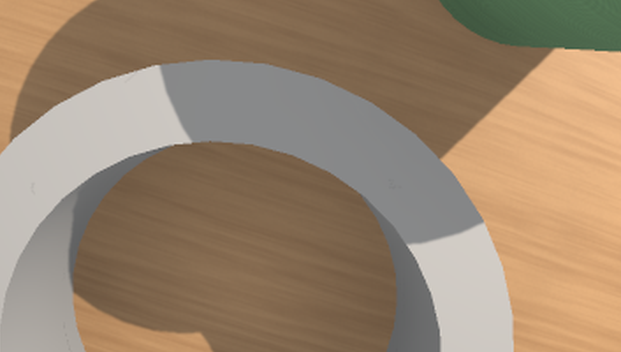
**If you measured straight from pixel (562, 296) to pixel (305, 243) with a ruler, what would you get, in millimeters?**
approx. 64 mm

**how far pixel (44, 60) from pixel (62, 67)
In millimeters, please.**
approx. 5 mm

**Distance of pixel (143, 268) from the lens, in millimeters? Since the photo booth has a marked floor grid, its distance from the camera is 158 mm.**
158 mm

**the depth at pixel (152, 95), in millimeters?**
approx. 109 mm

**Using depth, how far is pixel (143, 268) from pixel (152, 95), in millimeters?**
approx. 60 mm

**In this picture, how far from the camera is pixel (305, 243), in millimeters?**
approx. 159 mm

